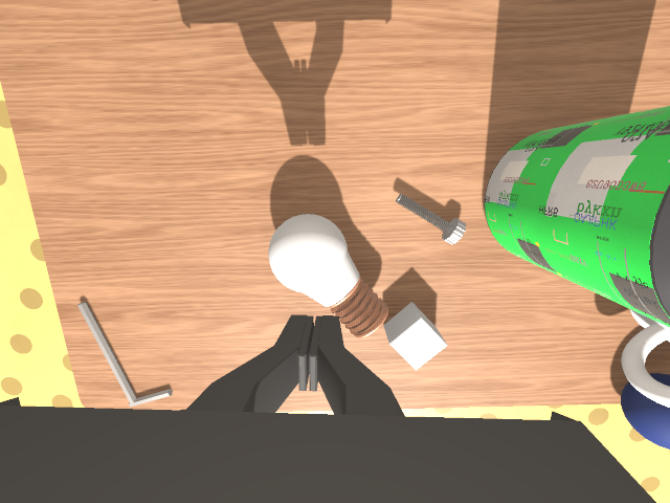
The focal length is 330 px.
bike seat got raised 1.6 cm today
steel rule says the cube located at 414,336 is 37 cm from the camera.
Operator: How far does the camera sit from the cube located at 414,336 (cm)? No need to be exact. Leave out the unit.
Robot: 37
